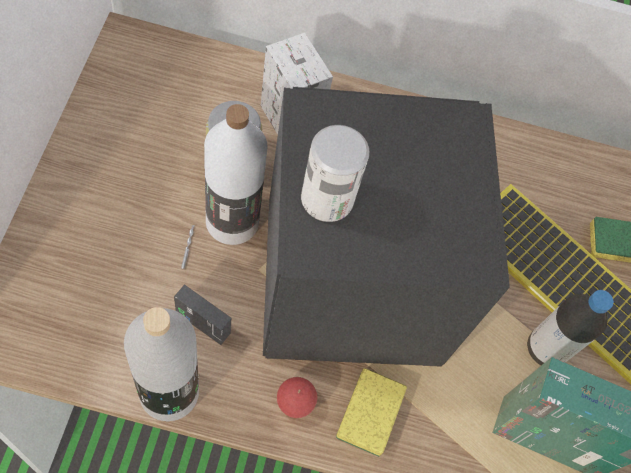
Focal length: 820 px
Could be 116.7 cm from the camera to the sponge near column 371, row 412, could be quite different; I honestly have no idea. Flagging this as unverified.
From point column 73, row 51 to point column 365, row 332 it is 69.9 cm.
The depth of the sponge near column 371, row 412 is 121 cm.
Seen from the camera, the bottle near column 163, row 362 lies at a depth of 98.2 cm.
